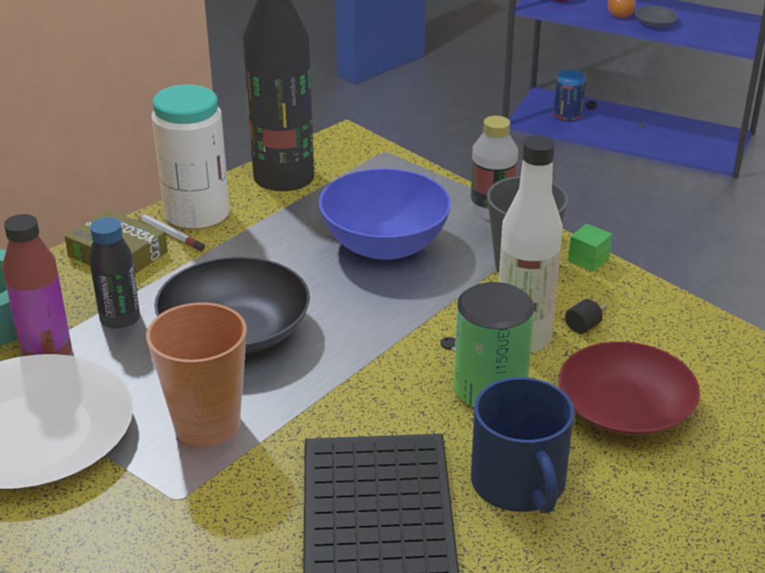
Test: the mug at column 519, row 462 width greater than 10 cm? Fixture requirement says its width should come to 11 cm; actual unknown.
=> No
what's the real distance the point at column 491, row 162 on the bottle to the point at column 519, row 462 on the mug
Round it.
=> 49 cm
